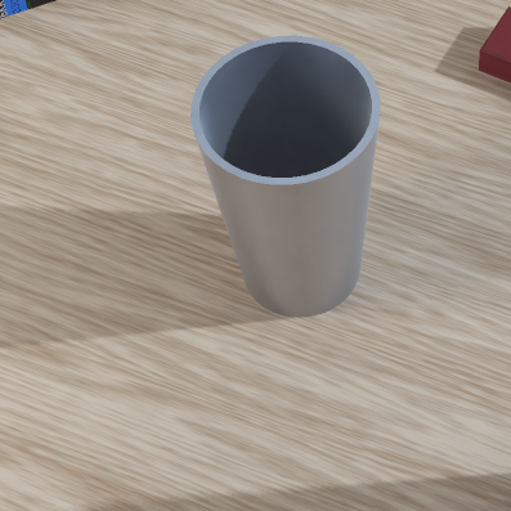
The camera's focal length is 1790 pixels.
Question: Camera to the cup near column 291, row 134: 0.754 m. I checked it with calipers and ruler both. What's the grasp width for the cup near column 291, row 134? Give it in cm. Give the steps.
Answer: Distance = 75.4 cm (your figure)
Edge pixels: (218, 201), (375, 147)
Size in the image = √((375 - 218)² + (201 - 147)²) = 166 px
Actual size = distance · size in the image / focal length = 75.4 · 166 / 1790 = 7.0 cm
